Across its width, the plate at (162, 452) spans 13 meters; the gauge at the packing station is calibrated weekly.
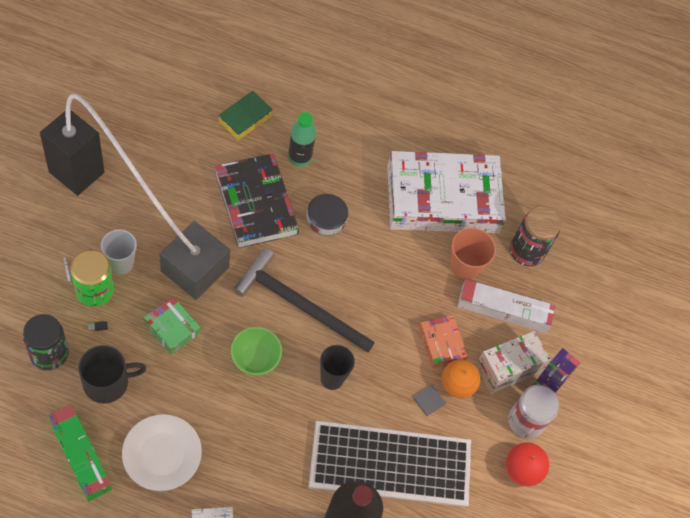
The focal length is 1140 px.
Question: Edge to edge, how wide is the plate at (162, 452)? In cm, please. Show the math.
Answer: 13 meters can't be right, so I'll go by the picture.
Distance from the camera ≈ 210.1 cm
Edge pixels: (133, 480), (189, 425)
Span in the image = sqrt((189 - 133)^2 + (480 - 425)^2) = 78 px
True span = distance from the camera * span in the image / focal length = 210.1 * 78 / 1140 = 14.4 cm
